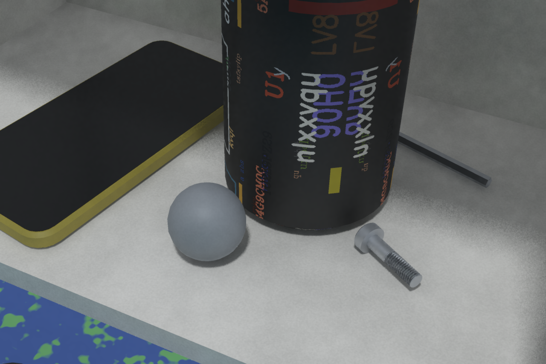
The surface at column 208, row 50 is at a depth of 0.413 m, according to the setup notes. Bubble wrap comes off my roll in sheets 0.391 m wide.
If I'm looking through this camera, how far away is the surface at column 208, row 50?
0.413 m.
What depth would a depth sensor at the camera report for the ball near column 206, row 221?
0.275 m.
